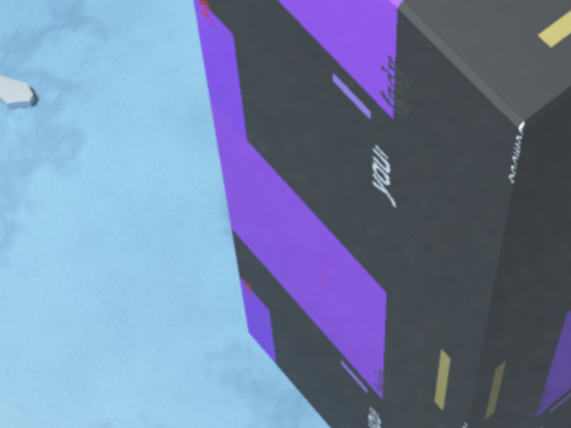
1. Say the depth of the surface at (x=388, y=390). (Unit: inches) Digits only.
12.5
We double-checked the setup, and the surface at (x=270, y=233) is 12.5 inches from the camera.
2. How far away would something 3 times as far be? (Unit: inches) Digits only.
37.5
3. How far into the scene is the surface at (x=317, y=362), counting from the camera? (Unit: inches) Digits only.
13.9
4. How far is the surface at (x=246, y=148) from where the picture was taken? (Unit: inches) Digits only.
11.6
